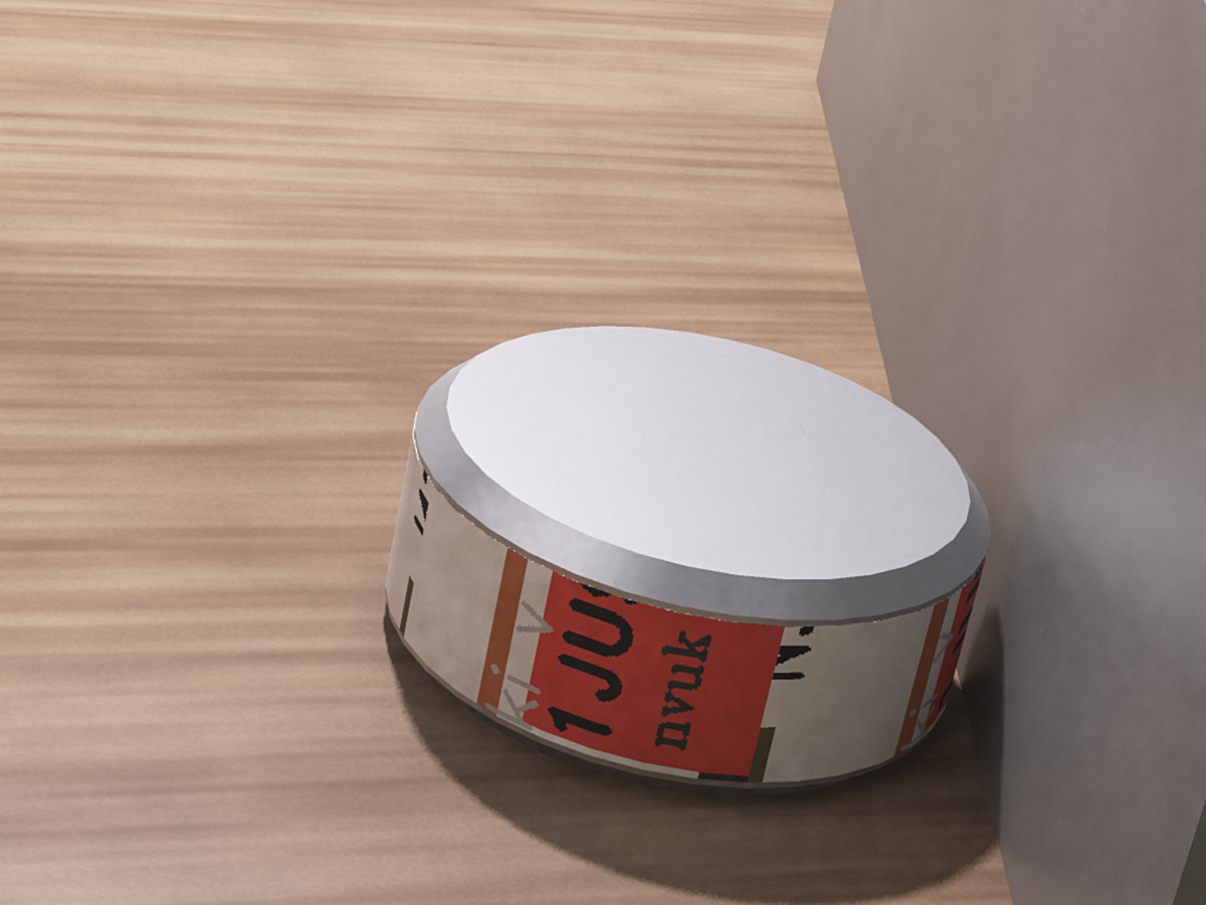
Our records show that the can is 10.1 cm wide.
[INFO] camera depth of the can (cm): 54.9
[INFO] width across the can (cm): 10.1
